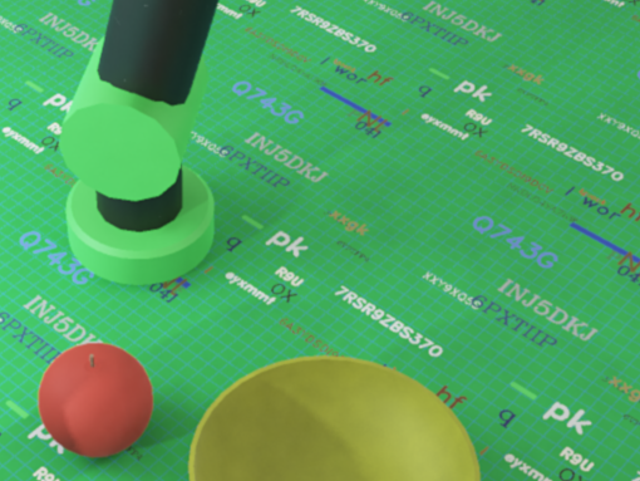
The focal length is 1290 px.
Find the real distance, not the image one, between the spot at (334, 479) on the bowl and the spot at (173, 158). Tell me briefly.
I'd say 234 millimeters.
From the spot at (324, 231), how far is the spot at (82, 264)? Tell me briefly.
roughly 185 millimeters
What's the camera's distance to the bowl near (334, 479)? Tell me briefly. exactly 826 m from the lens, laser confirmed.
I think there's been a mix-up: it looks like 826 millimeters, not 826 m.
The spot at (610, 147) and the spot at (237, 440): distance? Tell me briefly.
Roughly 434 millimeters.
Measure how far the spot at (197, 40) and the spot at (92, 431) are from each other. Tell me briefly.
~253 millimeters
